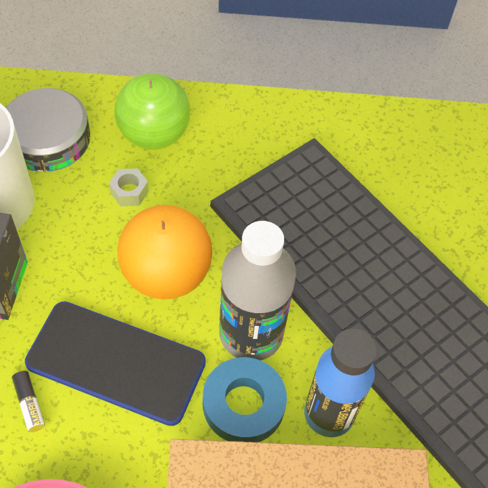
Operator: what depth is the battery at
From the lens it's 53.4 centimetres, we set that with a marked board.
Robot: 53.4 centimetres
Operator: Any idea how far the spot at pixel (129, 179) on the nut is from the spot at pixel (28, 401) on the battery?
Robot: 19.3 centimetres
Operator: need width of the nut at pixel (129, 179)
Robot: 2.9 centimetres
